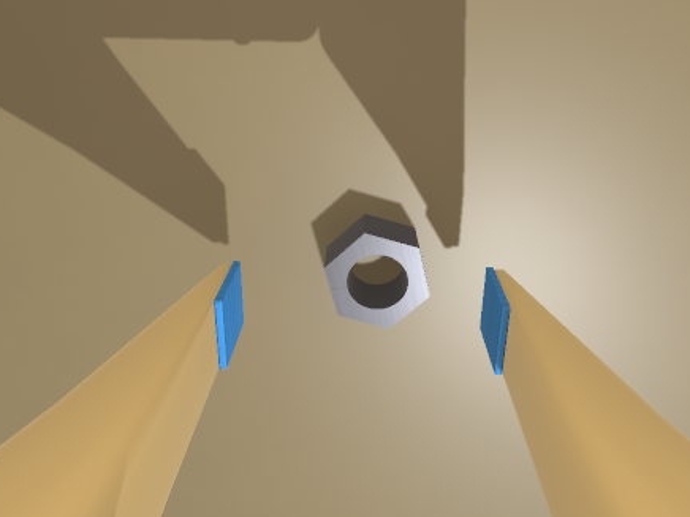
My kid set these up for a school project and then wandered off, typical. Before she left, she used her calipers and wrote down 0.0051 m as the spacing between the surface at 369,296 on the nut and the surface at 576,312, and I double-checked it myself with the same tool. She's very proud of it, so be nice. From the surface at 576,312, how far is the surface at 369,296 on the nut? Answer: I think there's been a mix-up: it looks like 0.064 m, not 0.0051 m.
